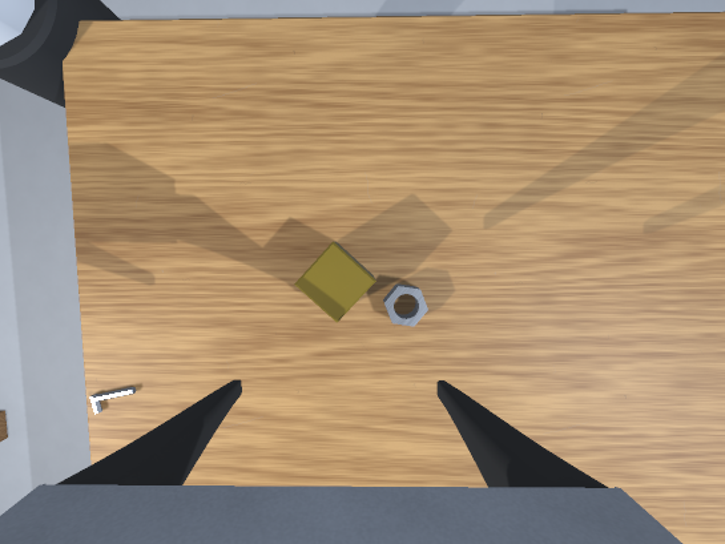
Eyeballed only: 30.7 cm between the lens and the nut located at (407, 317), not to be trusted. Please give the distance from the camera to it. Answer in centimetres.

Roughly 23.8 cm.

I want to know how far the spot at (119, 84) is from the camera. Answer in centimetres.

Its depth is about 22.9 cm.

